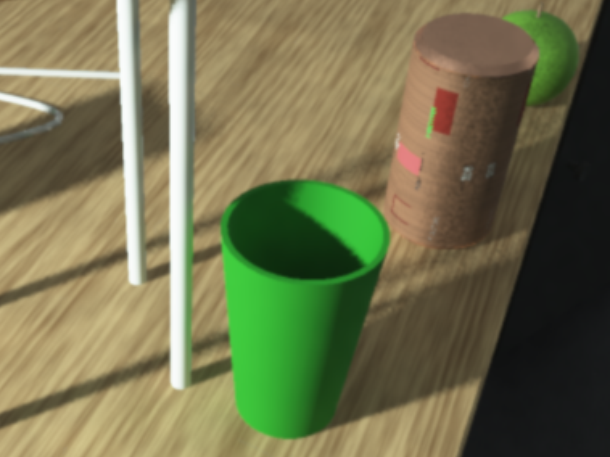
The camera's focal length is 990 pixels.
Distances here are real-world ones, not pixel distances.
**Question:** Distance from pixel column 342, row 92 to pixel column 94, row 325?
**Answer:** 29.6 cm

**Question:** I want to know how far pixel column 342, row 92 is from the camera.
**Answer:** 74.3 cm

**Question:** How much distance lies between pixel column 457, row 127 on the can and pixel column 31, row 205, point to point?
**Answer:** 26.1 cm

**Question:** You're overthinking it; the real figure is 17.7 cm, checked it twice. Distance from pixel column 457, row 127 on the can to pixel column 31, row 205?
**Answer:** 17.7 cm

